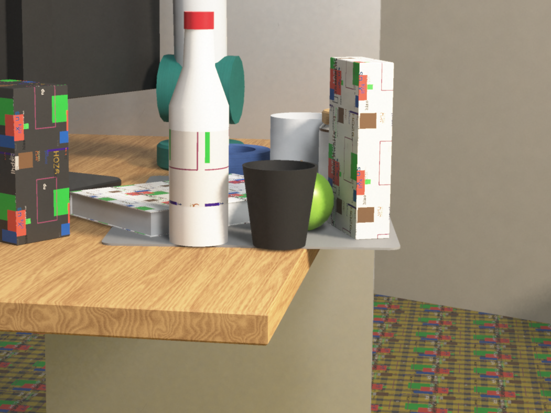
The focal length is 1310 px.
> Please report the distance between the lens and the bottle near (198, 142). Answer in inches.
About 50.5 inches.
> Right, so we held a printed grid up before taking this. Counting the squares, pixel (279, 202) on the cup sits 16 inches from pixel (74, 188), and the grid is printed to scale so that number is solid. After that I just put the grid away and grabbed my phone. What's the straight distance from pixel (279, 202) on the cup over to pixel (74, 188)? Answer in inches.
16 inches.
